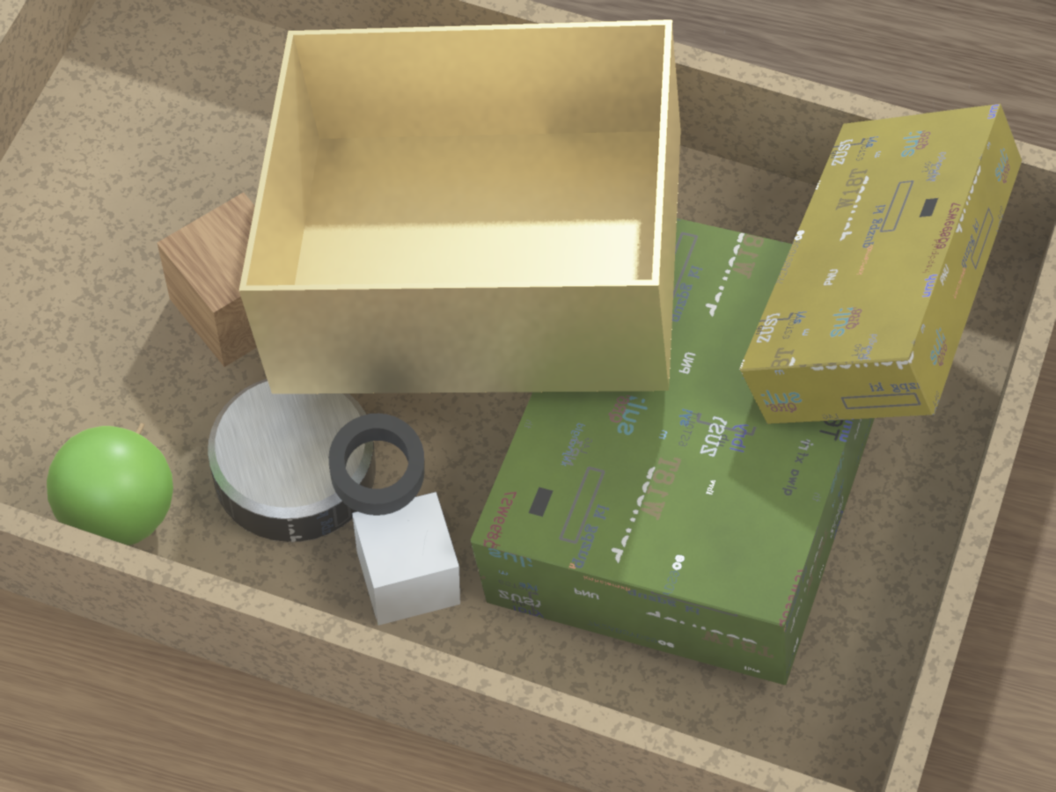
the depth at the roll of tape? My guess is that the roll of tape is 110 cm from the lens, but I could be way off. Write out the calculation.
Real size: about 4.7 cm
Edges: (329, 464), (423, 464)
Size in the image = 423 - 329 = 94 px
Focal length: about 2350 px
Depth = focal length * real size / size in the image = 2350 * 4.7 / 94 = 117.5 cm
